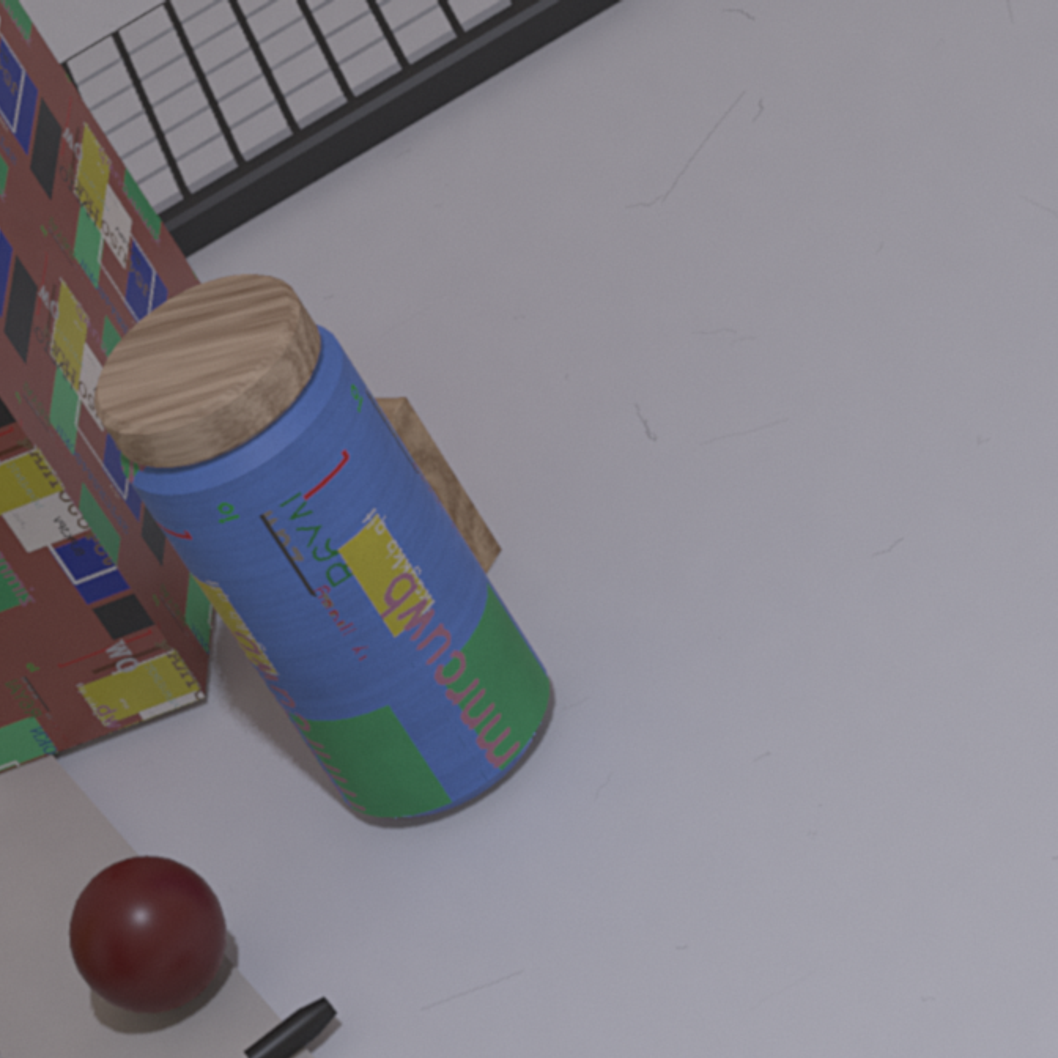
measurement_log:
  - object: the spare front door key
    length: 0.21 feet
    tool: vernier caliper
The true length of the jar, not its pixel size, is 0.5 feet.
